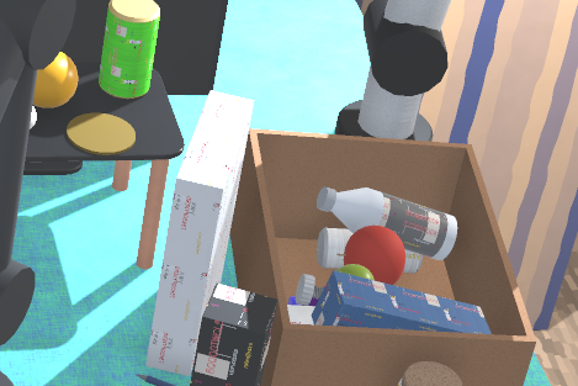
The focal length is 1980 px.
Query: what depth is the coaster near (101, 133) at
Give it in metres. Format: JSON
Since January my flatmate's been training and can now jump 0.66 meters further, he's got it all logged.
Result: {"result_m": 2.46}
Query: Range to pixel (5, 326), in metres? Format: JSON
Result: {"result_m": 2.18}
